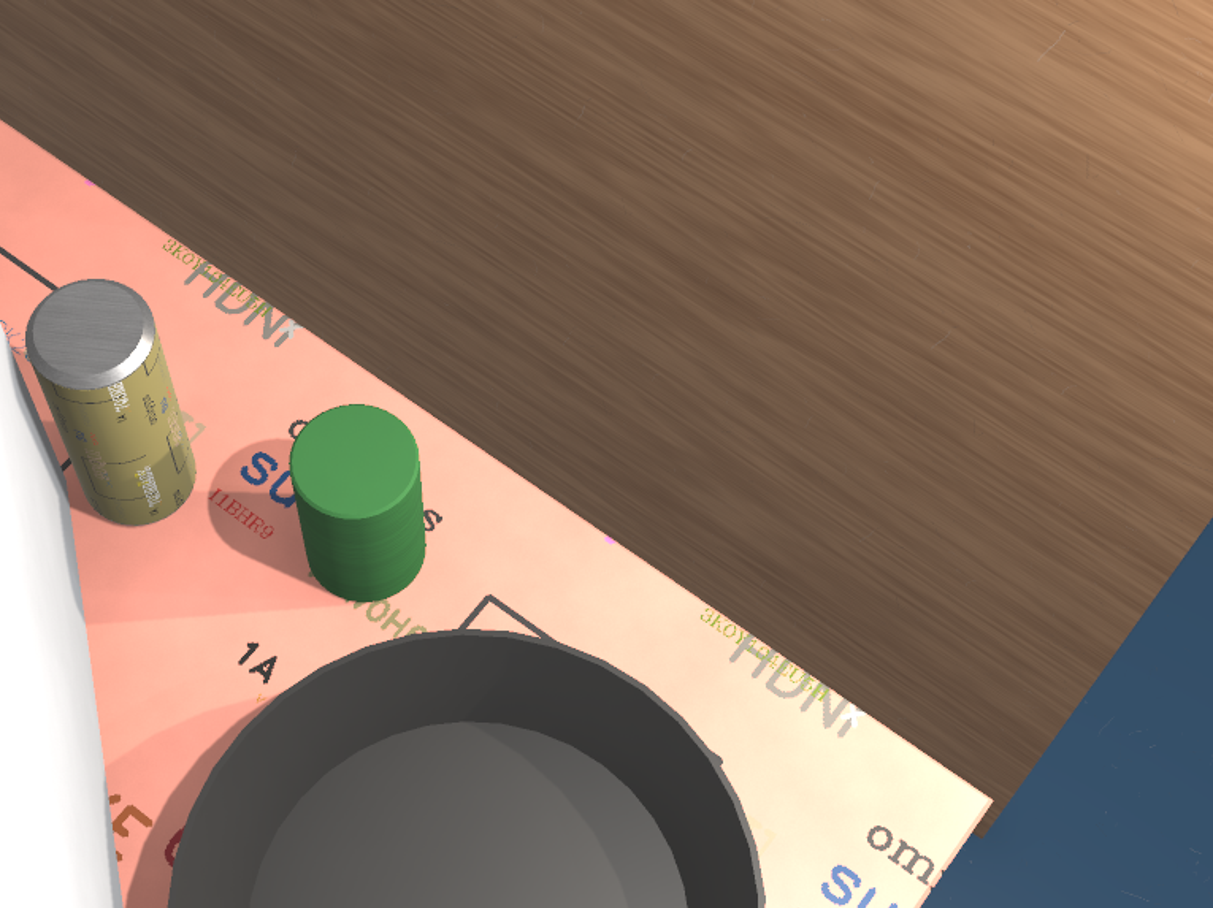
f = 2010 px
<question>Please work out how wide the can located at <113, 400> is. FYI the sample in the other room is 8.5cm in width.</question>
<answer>around 5.1cm</answer>
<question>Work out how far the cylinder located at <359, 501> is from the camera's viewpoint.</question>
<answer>around 83.8cm</answer>
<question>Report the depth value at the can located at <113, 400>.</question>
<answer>around 82.4cm</answer>
